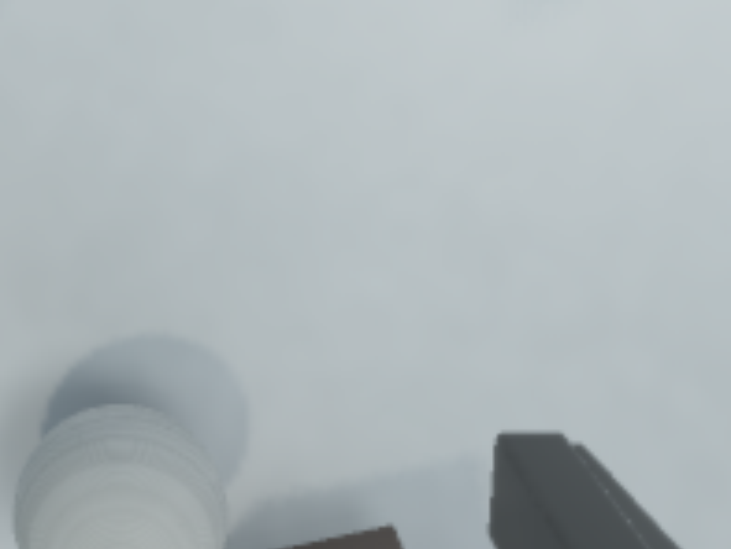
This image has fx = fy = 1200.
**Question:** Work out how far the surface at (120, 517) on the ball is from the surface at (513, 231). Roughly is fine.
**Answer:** 9 cm

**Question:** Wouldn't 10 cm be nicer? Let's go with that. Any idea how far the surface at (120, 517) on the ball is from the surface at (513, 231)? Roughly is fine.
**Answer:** 9 cm

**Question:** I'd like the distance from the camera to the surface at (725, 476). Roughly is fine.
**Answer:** 27 cm

